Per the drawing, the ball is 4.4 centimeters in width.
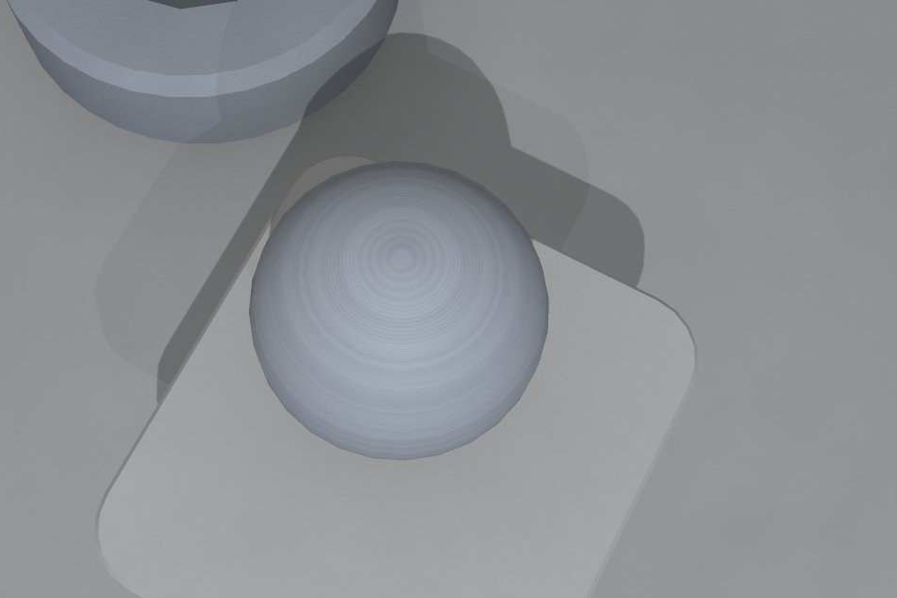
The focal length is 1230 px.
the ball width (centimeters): 4.4
